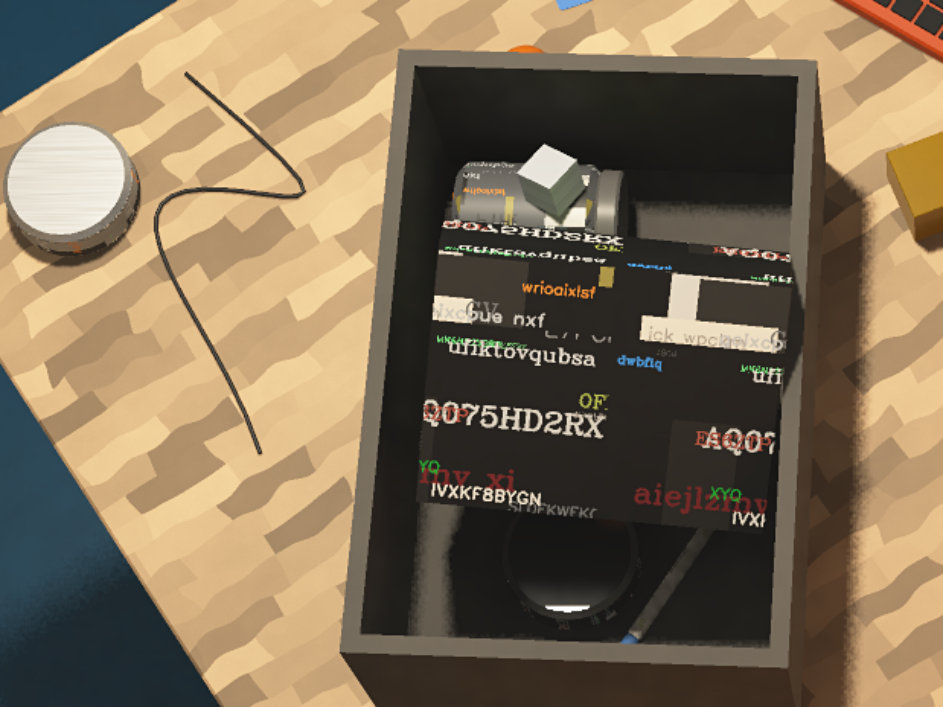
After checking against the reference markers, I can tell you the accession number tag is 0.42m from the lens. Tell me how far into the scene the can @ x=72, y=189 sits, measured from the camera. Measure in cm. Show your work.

Actual size: about 8.4 cm
Edge pixels: (17, 225), (126, 152)
Size in the image = sqrt((126 - 17)^2 + (225 - 152)^2) = 131 px
Focal length: about 3540 px
Depth = focal length * actual size / size in the image = 3540 * 8.4 / 131 = 227.0 cm
